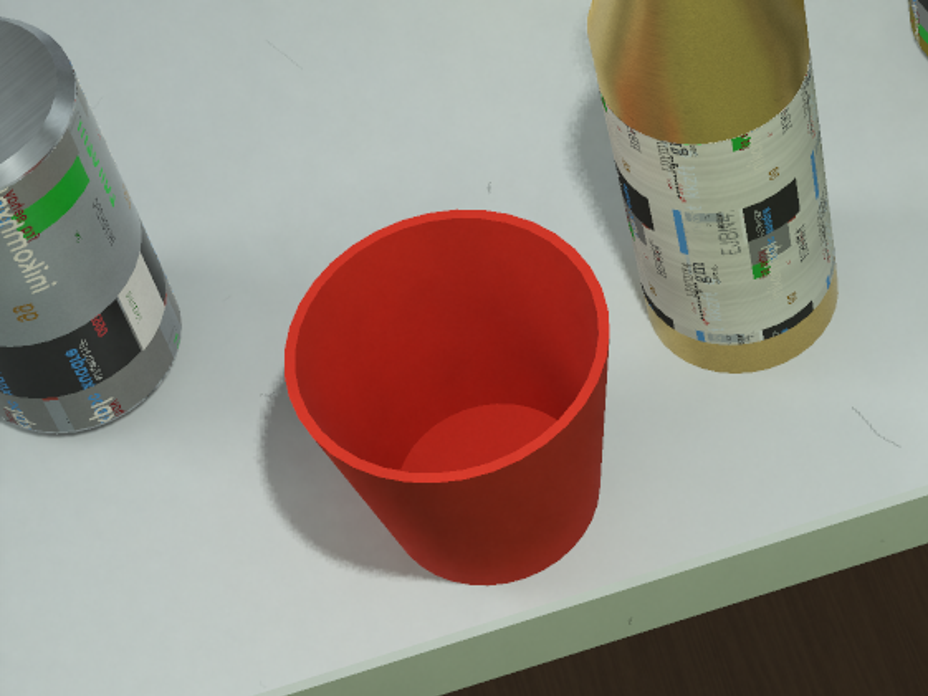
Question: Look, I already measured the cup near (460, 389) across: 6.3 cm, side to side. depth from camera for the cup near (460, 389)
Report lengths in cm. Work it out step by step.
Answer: Physical size ≈ 6.3 cm (as stated)
Edge pixels: (286, 385), (604, 405)
Size in pixels = √((604 − 286)² + (405 − 385)²) = 319 px
Focal length ≈ 2930 px
Distance from the camera = focal length × physical size ÷ size in pixels = 2930 × 6.3 ÷ 319 = 57.9 cm
